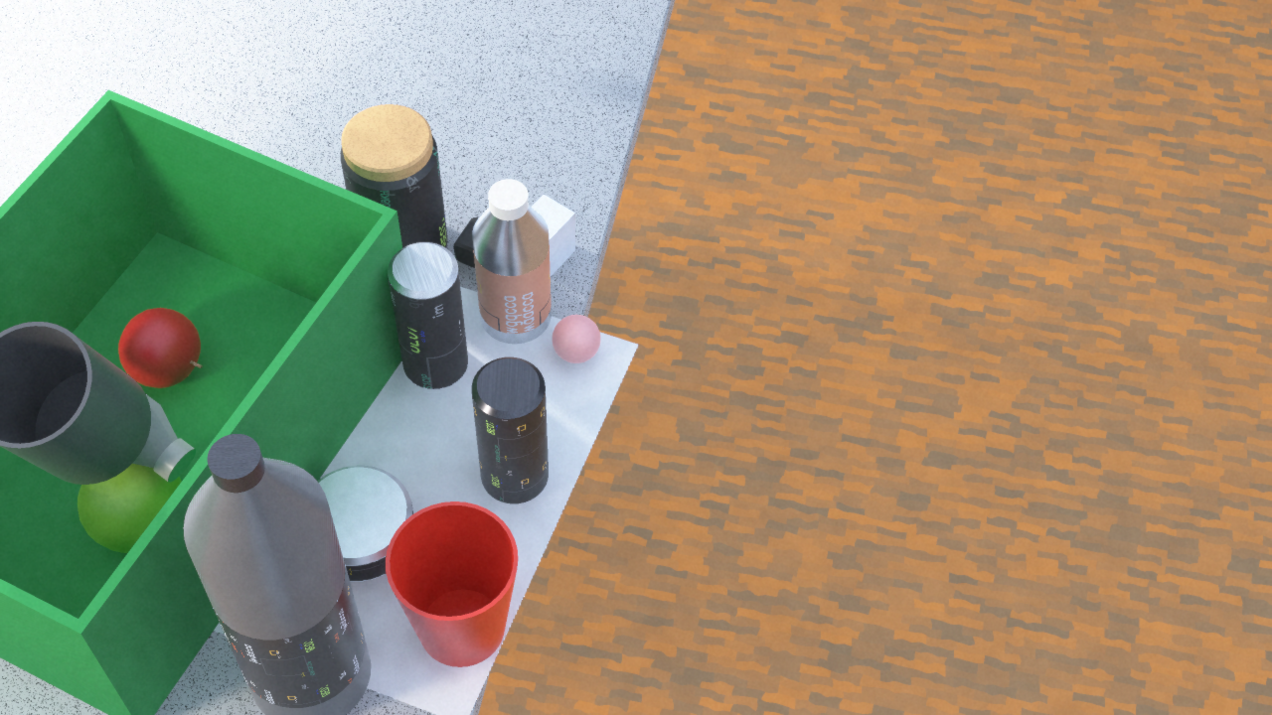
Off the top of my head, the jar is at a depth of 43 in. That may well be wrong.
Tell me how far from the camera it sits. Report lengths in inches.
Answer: 50 in
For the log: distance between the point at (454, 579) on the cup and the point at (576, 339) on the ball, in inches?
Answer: 9 in
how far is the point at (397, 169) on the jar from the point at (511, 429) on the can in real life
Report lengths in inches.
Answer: 10 in
